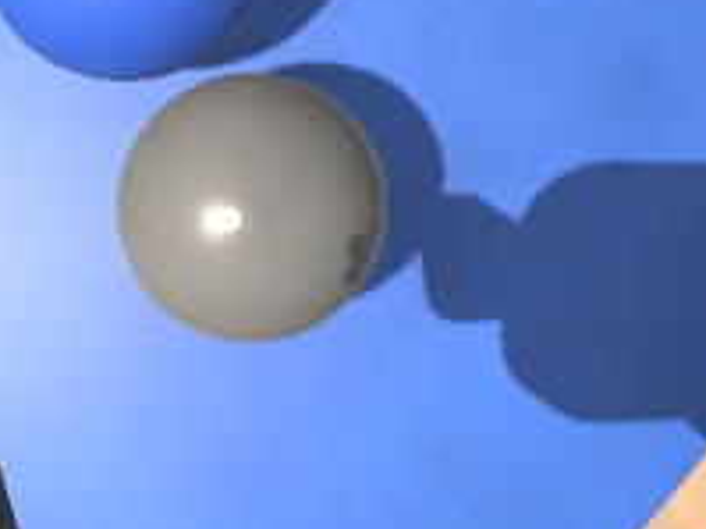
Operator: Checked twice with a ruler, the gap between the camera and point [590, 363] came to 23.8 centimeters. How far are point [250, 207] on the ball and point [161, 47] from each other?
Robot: It comes to 3.6 centimeters.
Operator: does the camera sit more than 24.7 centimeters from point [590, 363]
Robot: no
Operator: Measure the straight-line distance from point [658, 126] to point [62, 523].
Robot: 18.5 centimeters
